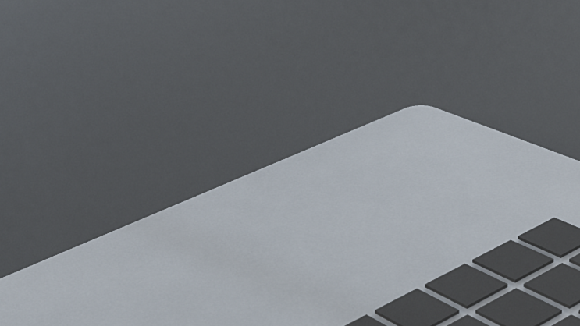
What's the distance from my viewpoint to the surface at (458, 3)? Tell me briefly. The camera is separated from the surface at (458, 3) by 61.9 cm.
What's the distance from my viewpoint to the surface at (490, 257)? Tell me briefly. The z-distance from the camera to the surface at (490, 257) is 38.6 cm.
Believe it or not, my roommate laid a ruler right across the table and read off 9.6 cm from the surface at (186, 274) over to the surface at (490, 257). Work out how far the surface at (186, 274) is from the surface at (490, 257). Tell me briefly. Measured point to point, the surface at (186, 274) and the surface at (490, 257) are 9.6 cm apart.
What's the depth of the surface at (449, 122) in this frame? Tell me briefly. The camera sees the surface at (449, 122) at a depth of 51.7 cm.
